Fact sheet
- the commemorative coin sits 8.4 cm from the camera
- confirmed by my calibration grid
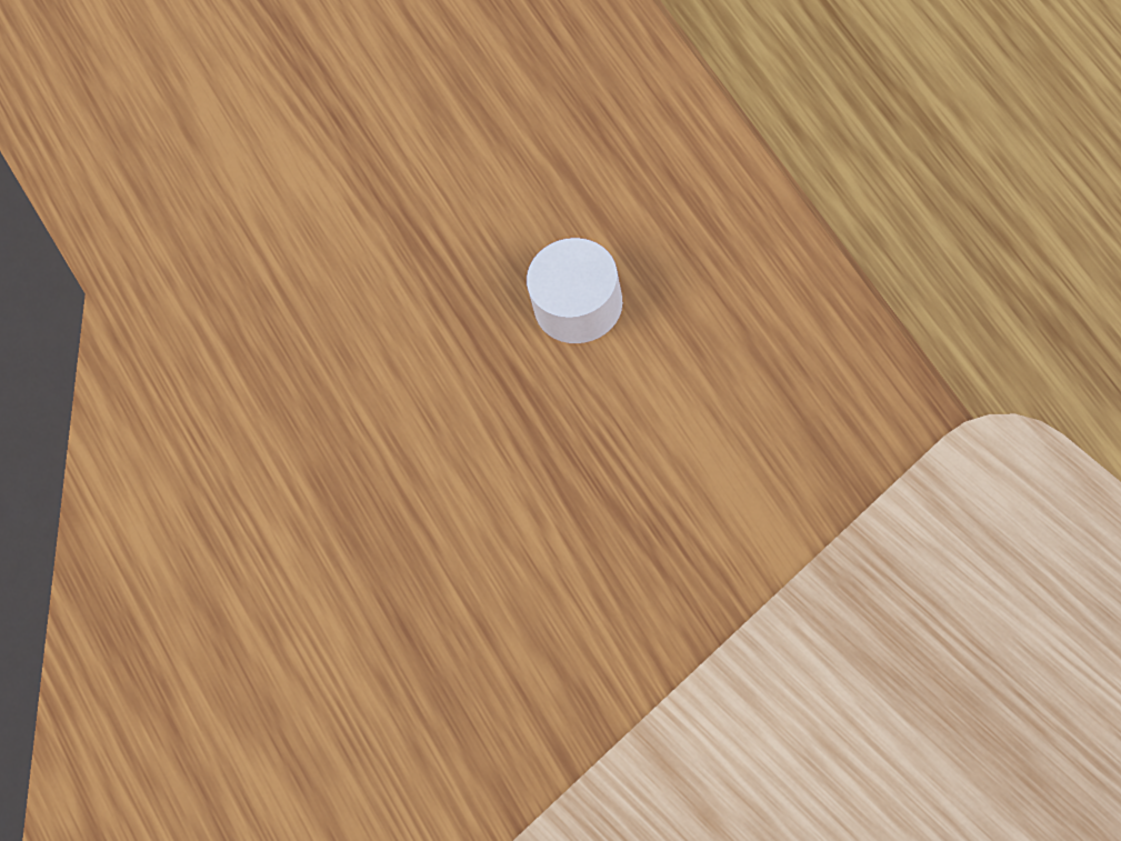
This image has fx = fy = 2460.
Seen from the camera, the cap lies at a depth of 51.6 cm.
